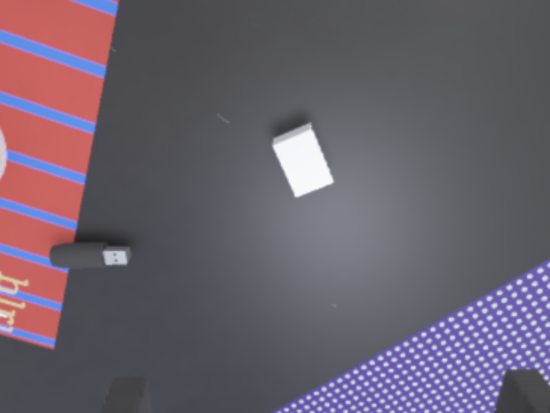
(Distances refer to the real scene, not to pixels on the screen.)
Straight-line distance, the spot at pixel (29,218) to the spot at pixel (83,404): 5 in.
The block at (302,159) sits 8 in from the camera.
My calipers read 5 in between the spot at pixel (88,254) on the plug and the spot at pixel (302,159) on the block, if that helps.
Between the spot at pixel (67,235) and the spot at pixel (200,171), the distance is 3 in.
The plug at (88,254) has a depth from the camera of 9 in.
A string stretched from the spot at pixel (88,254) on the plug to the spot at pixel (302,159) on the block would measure 5 in.
